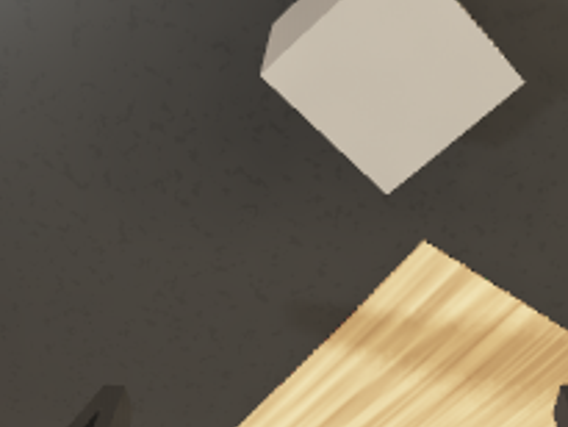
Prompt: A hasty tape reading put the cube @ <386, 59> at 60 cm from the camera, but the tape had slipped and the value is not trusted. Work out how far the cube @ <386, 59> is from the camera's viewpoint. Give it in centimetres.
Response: 9.4

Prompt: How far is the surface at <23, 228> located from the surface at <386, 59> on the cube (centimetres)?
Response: 9.8

